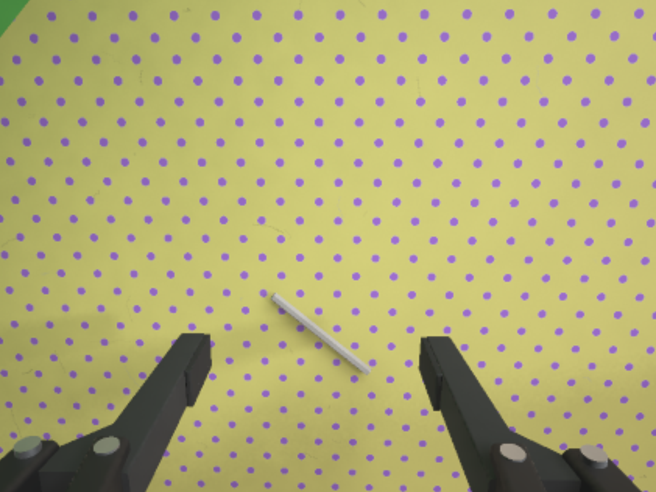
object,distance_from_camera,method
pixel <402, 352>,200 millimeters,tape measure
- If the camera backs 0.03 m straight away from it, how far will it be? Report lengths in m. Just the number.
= 0.23
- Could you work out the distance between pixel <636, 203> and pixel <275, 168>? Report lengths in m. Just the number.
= 0.142
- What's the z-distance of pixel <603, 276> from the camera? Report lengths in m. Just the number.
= 0.191
